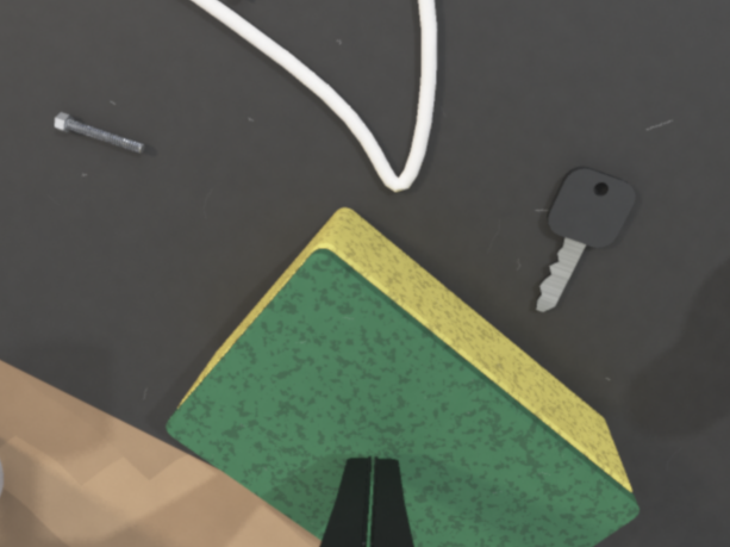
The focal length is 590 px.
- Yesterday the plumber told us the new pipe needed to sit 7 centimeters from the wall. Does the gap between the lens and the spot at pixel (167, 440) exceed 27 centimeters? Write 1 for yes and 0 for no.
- 0
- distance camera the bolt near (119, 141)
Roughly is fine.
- 17 centimeters
